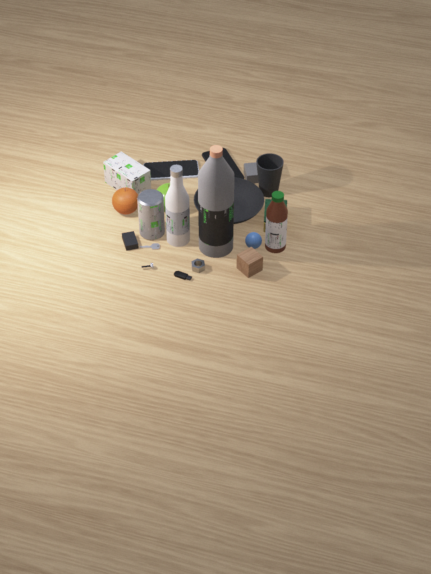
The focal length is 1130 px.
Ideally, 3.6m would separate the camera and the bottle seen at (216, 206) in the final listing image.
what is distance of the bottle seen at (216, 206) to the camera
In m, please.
I'd say 2.73m.
